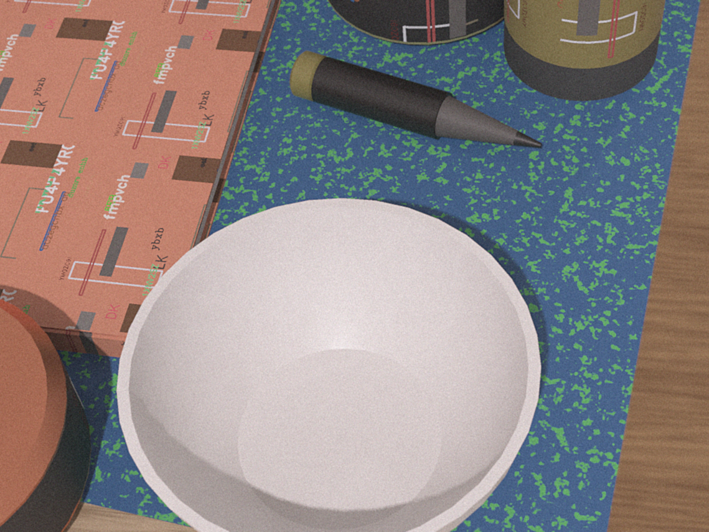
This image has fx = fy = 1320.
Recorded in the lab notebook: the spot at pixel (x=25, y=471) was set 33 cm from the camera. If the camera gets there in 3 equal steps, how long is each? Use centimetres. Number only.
11
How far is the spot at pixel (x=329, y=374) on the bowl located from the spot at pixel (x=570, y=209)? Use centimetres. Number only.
9.5
